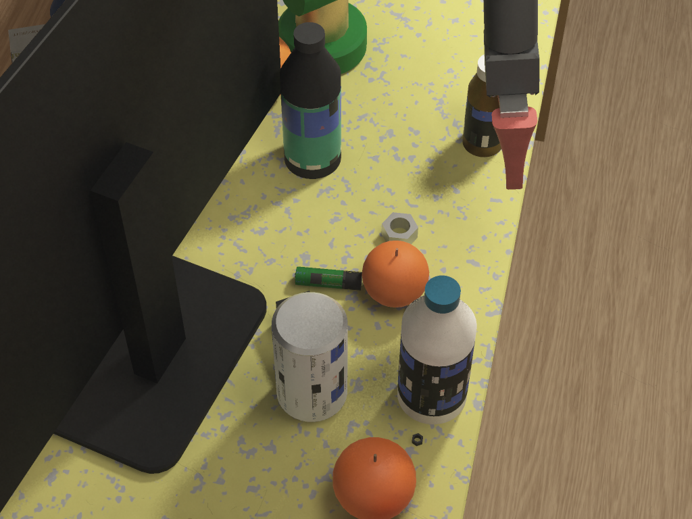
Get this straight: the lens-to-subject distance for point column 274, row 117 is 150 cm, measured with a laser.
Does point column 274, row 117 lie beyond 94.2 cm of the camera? yes
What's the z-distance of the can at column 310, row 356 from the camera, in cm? 116.9
